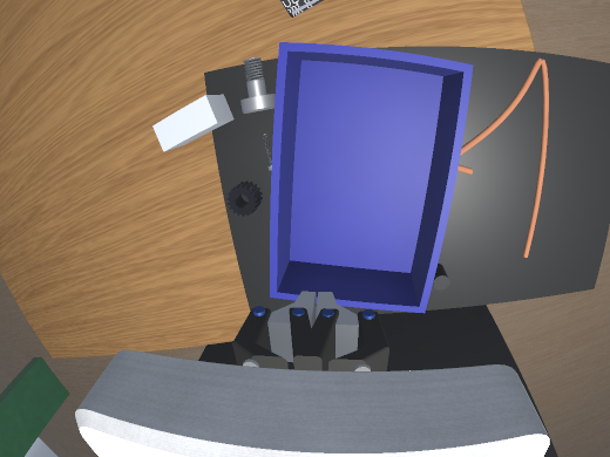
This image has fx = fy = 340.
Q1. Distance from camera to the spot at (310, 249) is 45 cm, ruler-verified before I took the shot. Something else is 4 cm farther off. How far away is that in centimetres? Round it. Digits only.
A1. 49

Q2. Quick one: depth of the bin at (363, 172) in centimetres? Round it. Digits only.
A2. 40

